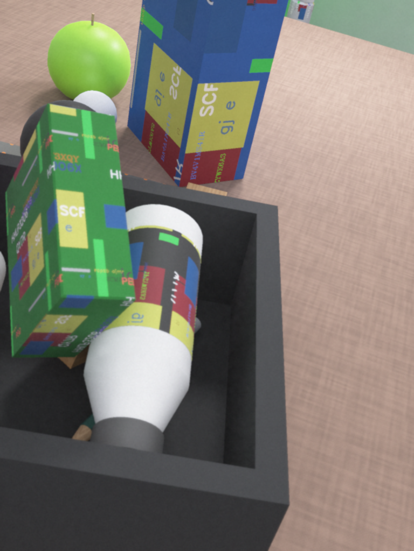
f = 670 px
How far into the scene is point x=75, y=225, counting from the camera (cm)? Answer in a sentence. Point x=75, y=225 sits about 25.5 centimetres away.
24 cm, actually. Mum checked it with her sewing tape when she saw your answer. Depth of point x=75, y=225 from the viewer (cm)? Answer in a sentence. I'll go with the given 24 centimetres.
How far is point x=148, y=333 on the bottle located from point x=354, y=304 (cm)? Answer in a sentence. I get 20.6 centimetres.
